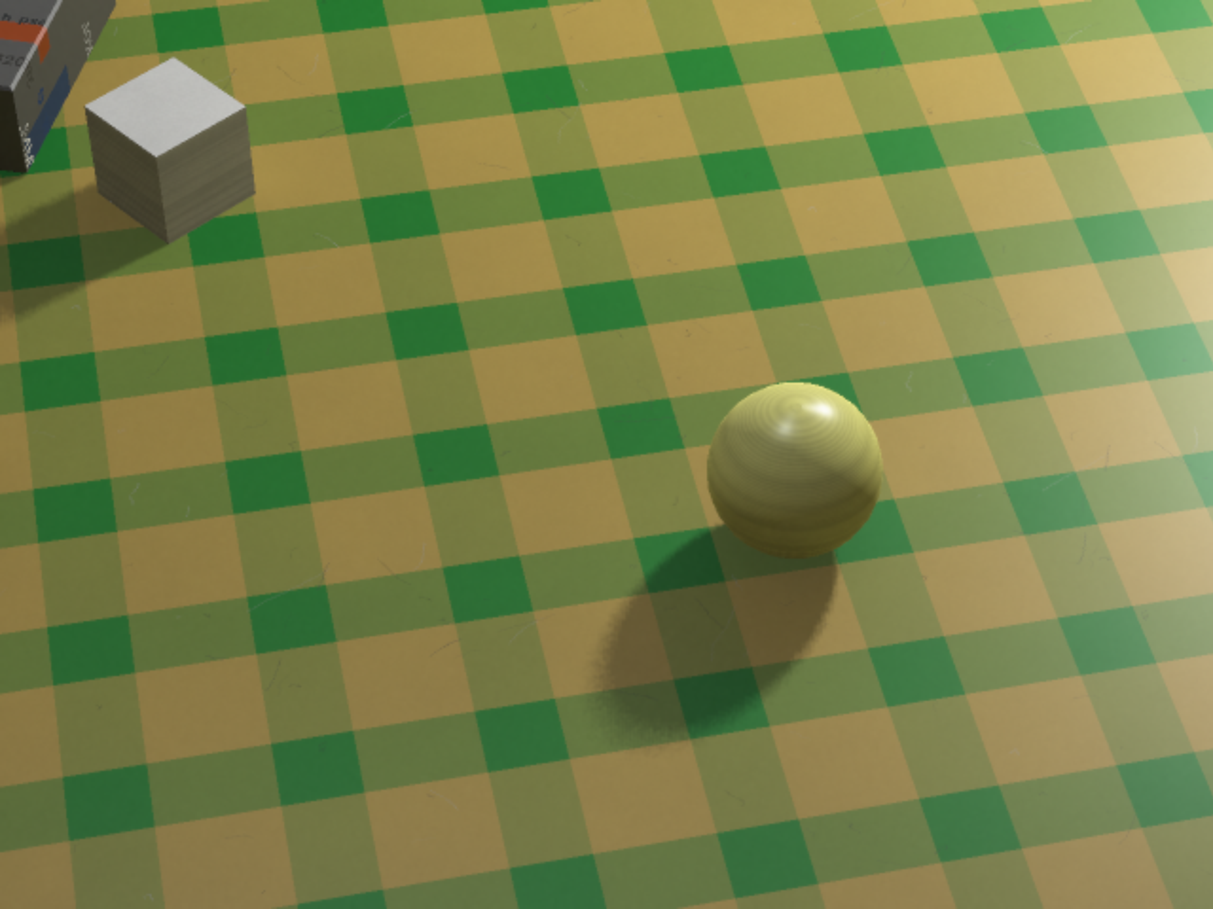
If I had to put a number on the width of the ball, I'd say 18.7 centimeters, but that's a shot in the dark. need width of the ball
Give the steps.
Distance ≈ 72.6 cm
Edges: (707, 470), (882, 470)
Span in pixels = 882 - 707 = 175 px
Focal length ≈ 3260 px
True span = distance · span in pixels / focal length = 72.6 · 175 / 3260 = 3.9 cm
